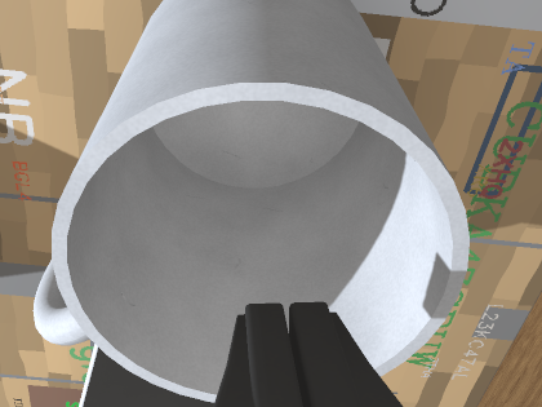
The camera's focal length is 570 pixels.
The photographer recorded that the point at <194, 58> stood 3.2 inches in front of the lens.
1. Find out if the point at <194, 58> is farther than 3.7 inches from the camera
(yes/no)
No
